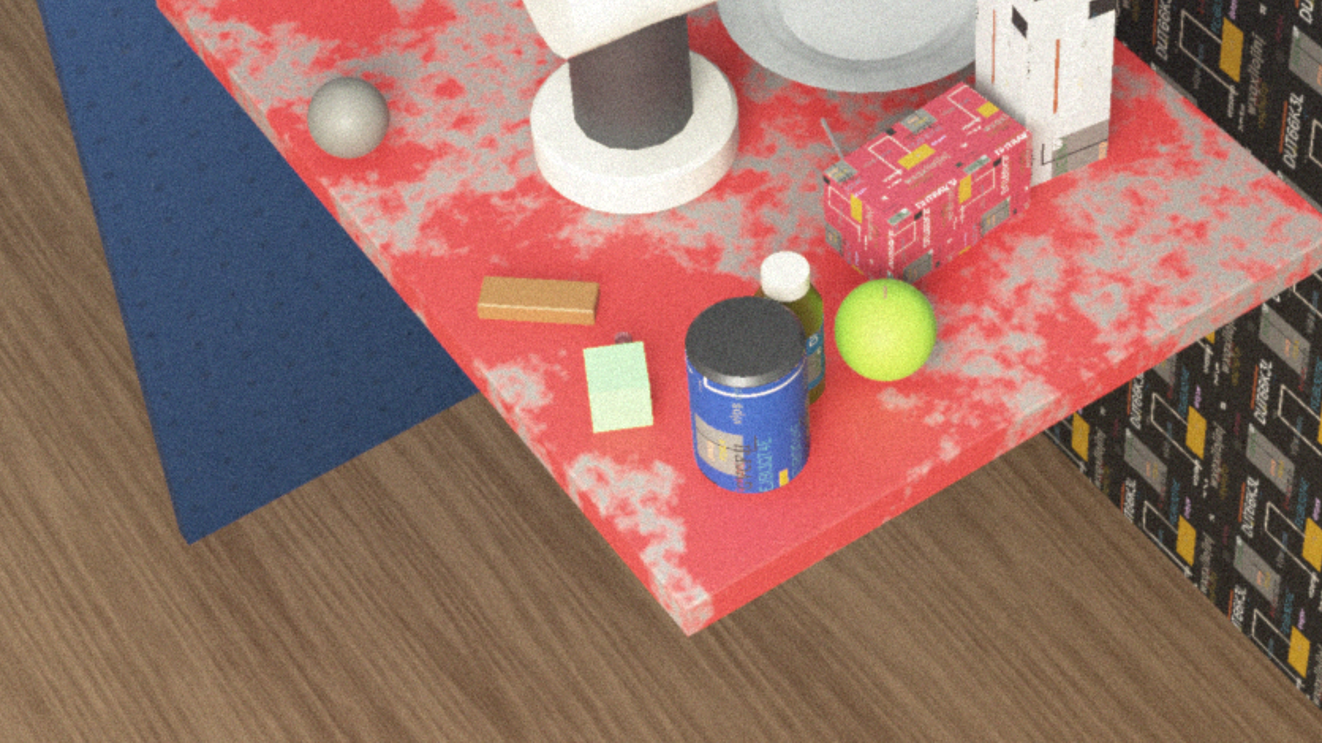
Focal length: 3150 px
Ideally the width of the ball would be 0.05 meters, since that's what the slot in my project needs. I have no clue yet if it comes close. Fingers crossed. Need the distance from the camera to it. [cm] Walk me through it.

Actual size ≈ 5.5 cm
Edges: (307, 116), (388, 116)
Size in pixels = 388 - 307 = 81 px
Distance = focal length · actual size / size in pixels = 3150 · 5.5 / 81 = 213.9 cm
